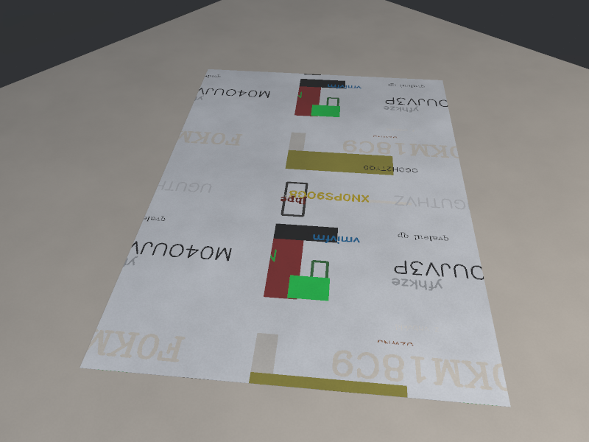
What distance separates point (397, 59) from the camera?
47.1 cm
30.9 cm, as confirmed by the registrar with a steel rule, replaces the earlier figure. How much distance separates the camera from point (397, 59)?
30.9 cm
